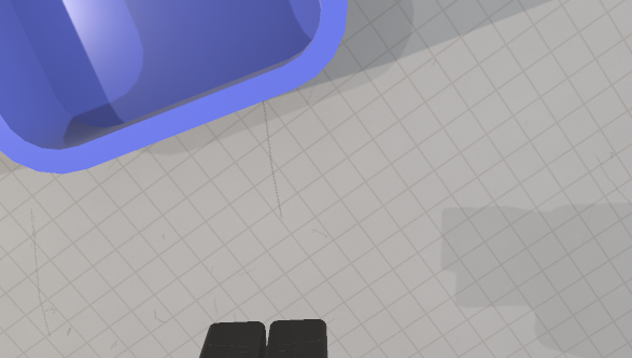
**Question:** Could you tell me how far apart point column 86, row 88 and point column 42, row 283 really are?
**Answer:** 2.7 in

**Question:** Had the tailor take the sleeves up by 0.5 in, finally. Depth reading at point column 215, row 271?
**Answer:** 8.2 in

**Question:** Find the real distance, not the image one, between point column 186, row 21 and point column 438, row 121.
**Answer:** 3.3 in

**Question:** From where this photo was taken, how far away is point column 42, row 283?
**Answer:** 8.3 in

